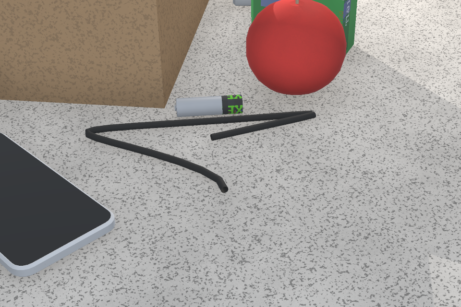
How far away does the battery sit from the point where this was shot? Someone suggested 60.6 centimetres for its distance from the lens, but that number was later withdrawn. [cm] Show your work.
Physical size: about 5.1 cm
Opposite edges: (175, 107), (242, 103)
Size in the image = sqrt((242 - 175)^2 + (107 - 103)^2) = 67 px
Focal length: about 760 px
Depth = focal length * physical size / size in the image = 760 * 5.1 / 67 = 57.9 cm
